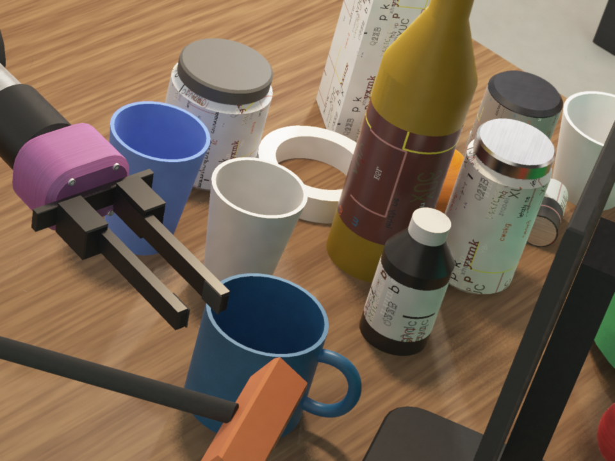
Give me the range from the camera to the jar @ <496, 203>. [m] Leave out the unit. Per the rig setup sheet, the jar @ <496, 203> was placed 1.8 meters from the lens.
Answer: 1.8
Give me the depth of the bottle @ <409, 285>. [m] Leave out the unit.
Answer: 1.72
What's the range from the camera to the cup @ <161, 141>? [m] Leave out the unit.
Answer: 1.81
